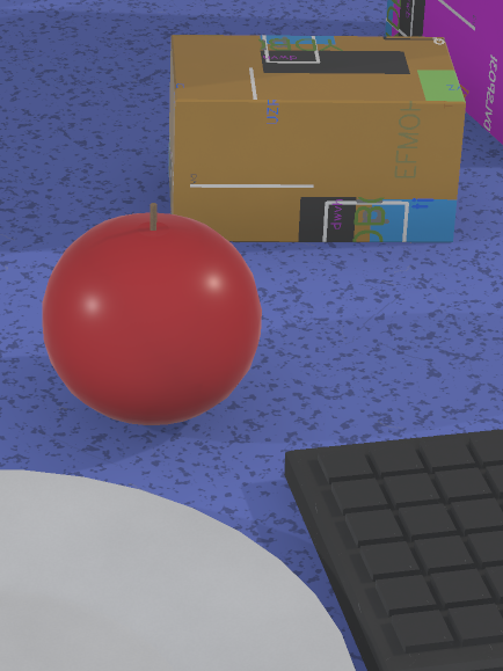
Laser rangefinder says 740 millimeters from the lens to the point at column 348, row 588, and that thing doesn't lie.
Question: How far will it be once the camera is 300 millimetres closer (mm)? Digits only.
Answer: 440

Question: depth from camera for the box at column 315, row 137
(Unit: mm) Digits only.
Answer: 945

